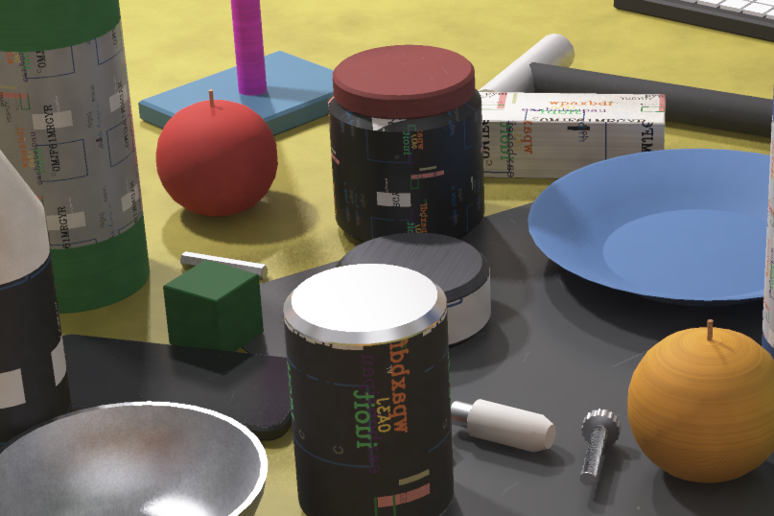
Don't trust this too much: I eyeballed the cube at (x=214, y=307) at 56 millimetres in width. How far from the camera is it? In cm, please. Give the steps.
True size ≈ 5.1 cm
Edges: (166, 310), (260, 302)
Size in the image = sqrt((260 - 166)^2 + (310 - 302)^2) = 94 px
Focal length ≈ 2130 px
Depth = focal length * true size / size in the image = 2130 * 5.1 / 94 = 115.6 cm
